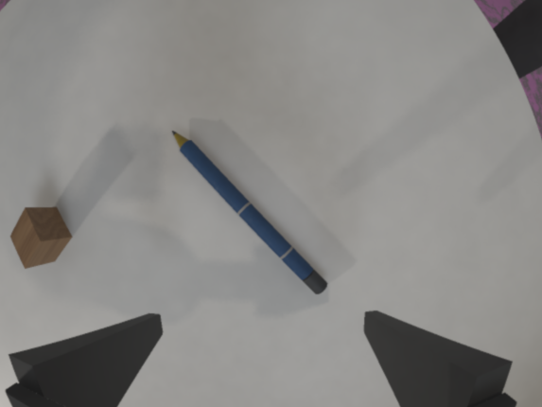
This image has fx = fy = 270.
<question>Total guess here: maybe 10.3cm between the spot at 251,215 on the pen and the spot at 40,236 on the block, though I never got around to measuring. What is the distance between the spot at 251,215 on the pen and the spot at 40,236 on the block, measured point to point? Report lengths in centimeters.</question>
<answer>15.2cm.</answer>
